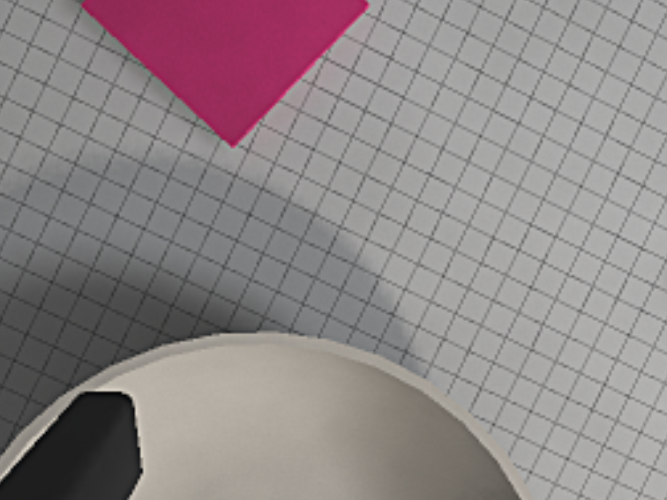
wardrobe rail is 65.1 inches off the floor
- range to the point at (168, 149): 9.3 inches
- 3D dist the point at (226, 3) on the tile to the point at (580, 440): 6.4 inches
